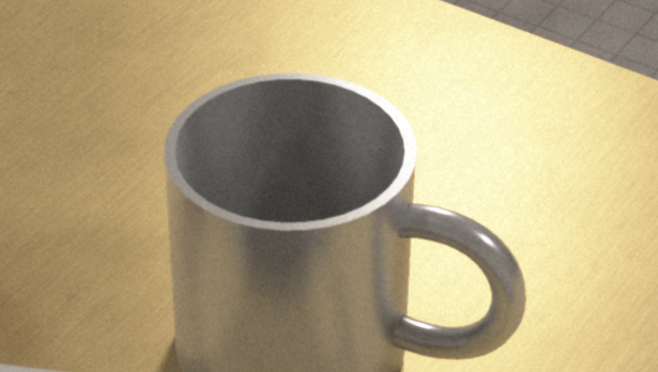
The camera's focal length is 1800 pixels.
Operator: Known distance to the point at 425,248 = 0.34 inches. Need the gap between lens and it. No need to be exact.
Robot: I think there's been a mix-up: it looks like 23 inches, not 0.34 inches.
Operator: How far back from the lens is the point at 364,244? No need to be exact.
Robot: Somewhere near 19 inches.
